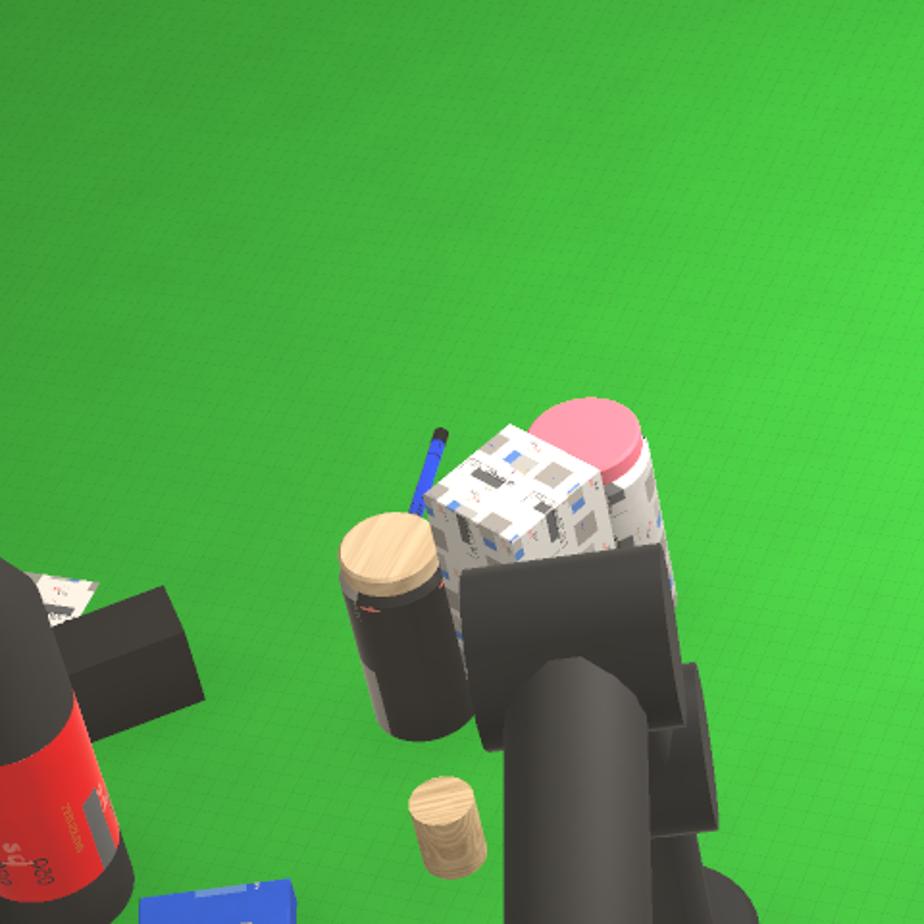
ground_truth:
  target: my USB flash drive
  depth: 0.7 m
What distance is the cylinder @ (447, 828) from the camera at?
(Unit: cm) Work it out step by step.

True span ≈ 3.7 cm
Edge pixels: (416, 836), (477, 820)
Span in pixels = √((477 - 416)² + (836 - 820)²) = 63 px
Focal length ≈ 3880 px
Depth = focal length × true span / span in pixels = 3880 × 3.7 / 63 = 227.9 cm
